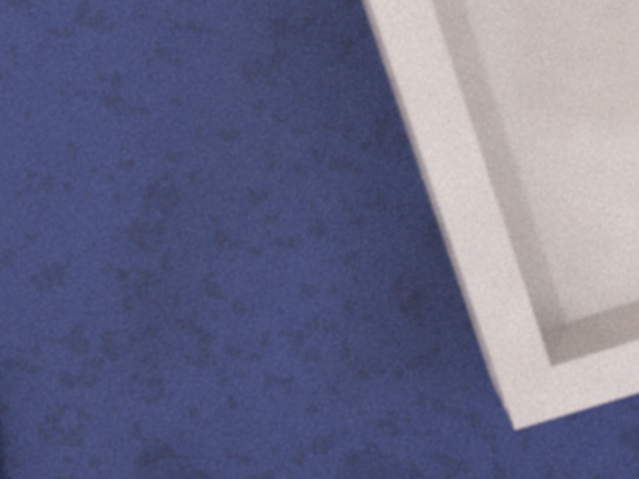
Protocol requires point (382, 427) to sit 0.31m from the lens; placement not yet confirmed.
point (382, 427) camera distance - 0.119m
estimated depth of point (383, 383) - 0.118m
